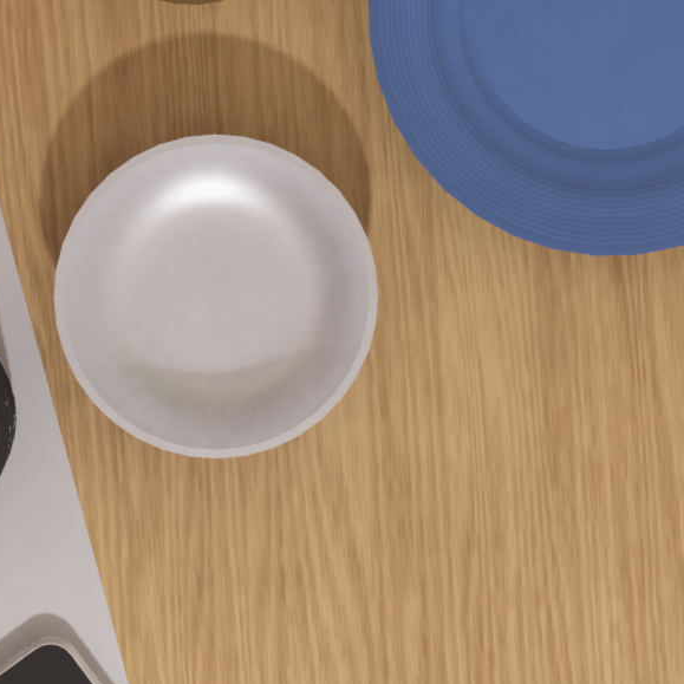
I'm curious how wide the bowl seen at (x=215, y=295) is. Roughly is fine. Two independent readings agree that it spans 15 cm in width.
15 cm
